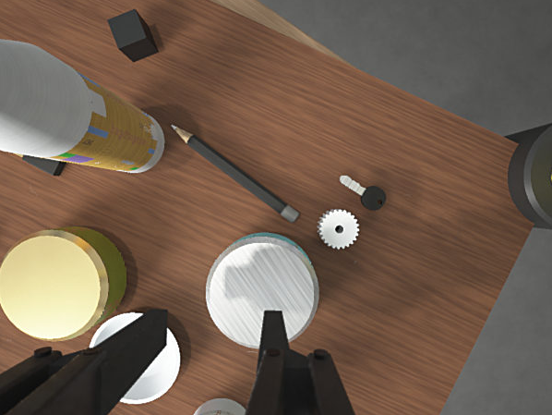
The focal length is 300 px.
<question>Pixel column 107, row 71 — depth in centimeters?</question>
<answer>25.6</answer>
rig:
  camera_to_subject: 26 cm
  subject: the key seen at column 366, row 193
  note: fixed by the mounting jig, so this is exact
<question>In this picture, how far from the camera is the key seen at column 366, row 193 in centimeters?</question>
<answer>26</answer>
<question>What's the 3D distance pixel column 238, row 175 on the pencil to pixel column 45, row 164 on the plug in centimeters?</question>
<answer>16.5</answer>
